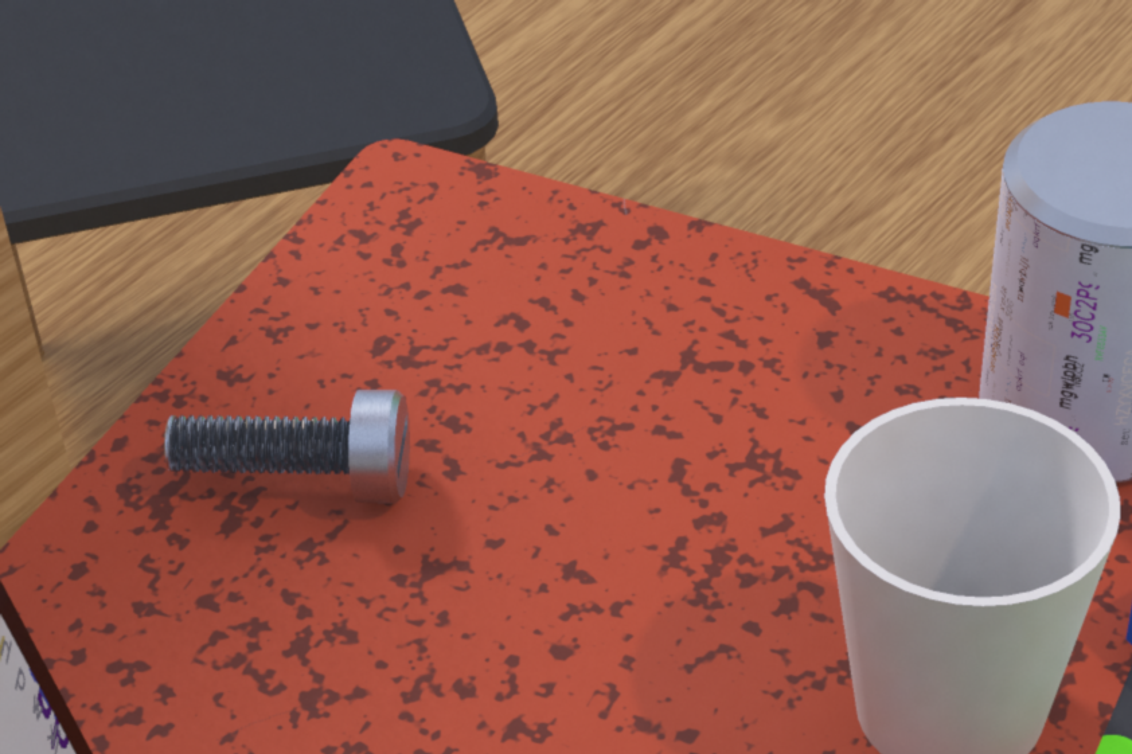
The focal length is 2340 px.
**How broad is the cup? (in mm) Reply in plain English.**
My estimate is 76 millimetres.

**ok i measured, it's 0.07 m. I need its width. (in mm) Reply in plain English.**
70 millimetres

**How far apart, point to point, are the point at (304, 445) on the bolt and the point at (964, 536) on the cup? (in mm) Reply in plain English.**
It comes to 205 millimetres.

